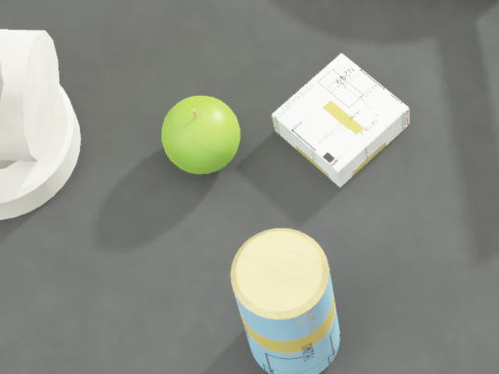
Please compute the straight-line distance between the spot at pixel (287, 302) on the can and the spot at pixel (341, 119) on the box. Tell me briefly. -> Close to 21.5 cm.
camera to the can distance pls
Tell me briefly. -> Depth: 101.2 cm.
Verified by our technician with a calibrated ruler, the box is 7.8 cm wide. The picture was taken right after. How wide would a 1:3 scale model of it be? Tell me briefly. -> Going by the figure you gave, it's 2.6 cm.
